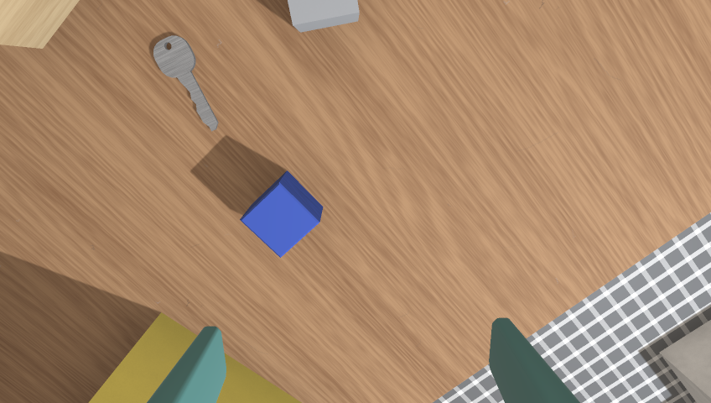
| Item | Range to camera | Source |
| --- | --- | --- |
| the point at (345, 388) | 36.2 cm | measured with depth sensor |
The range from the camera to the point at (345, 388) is 36.2 cm.
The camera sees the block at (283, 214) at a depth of 27.7 cm.
